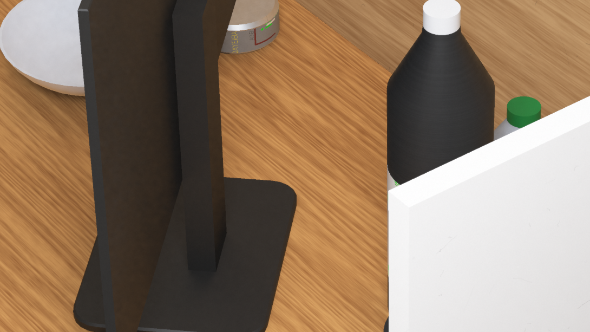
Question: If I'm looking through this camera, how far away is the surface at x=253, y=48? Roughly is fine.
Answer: ~2.6 m

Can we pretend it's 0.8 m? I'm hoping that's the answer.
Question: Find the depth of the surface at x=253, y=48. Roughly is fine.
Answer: ~2.6 m

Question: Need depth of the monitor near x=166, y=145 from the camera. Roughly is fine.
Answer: ~2.2 m

